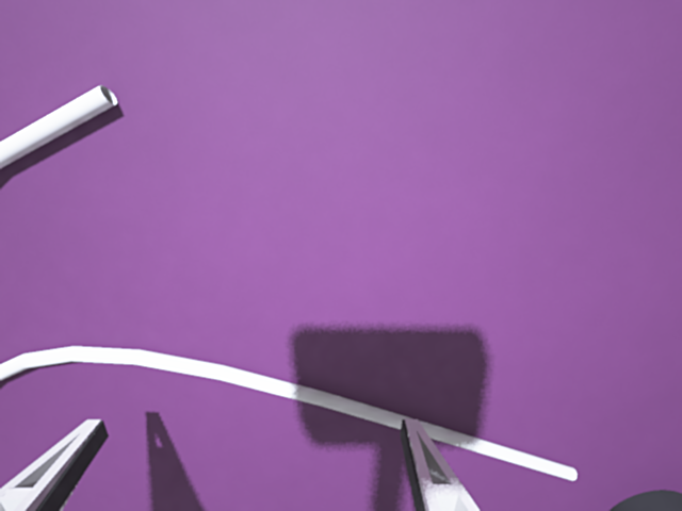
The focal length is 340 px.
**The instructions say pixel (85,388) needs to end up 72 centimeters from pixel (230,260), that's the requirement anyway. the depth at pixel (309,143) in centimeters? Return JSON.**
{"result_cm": 10.4}

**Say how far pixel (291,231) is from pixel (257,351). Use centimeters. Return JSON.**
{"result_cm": 5.1}

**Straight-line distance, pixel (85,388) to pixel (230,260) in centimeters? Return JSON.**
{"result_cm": 8.4}

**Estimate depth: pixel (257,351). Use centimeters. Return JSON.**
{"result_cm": 13.2}

